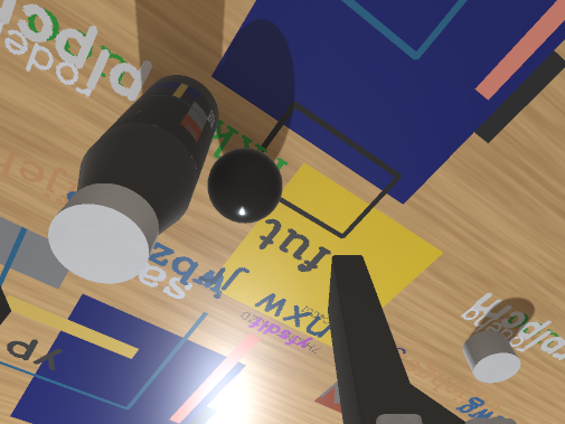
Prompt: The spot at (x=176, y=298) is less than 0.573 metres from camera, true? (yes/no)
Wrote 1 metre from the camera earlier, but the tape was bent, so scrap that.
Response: Yes

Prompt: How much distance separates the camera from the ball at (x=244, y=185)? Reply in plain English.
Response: The range from the camera to the ball at (x=244, y=185) is 0.216 metres.

